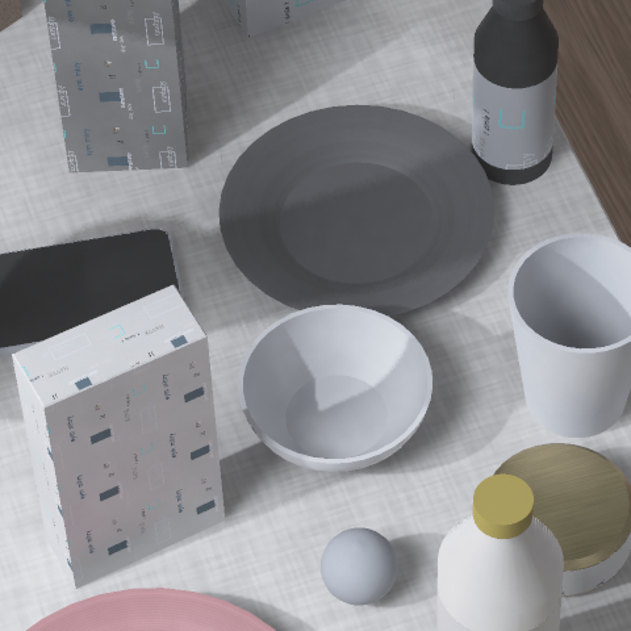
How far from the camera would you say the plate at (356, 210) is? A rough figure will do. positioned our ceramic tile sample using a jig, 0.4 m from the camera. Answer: 1.8 m
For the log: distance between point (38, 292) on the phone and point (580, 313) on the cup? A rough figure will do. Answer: 0.3 m
